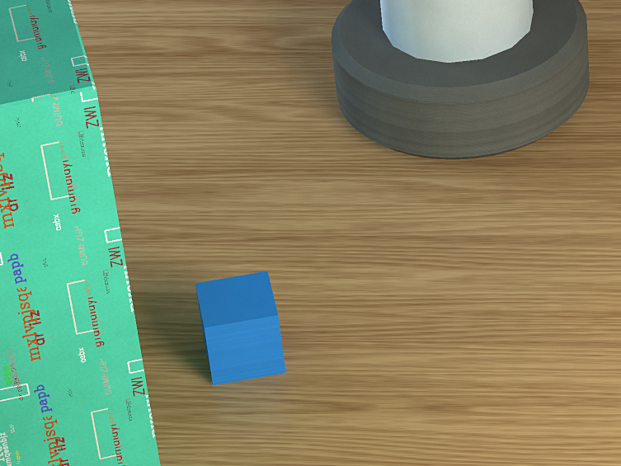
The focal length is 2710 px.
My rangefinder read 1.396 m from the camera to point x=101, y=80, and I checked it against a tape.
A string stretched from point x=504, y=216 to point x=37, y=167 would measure 0.349 m.
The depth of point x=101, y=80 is 1.396 m.
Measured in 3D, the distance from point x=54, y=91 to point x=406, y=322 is 0.298 m.
